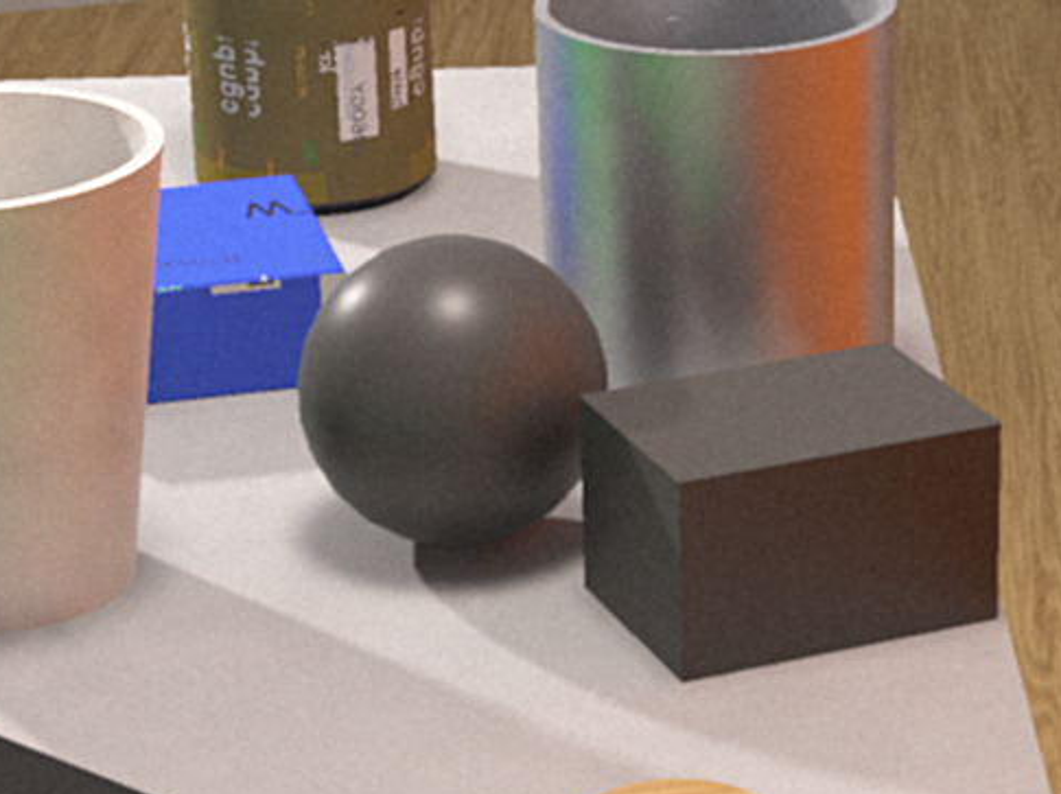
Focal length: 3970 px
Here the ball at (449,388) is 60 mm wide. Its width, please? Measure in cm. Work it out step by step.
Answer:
Physical span = 6.0 cm, as given
No estimate is needed, so the answer is 6.0 cm.
